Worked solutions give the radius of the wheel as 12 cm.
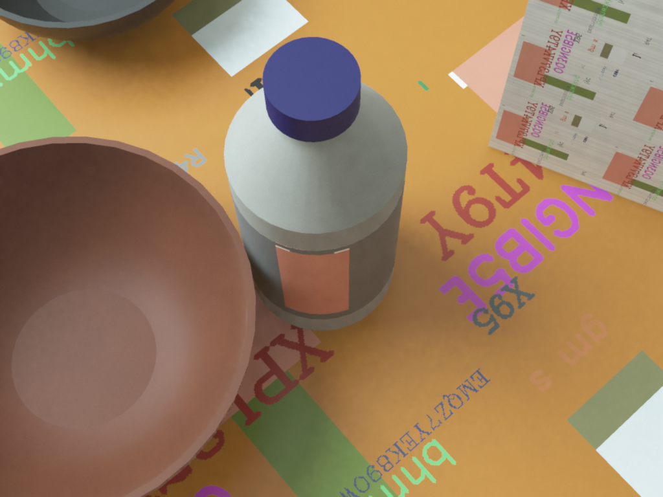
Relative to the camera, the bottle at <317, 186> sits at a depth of 31.5 cm.
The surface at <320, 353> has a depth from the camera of 41.6 cm.
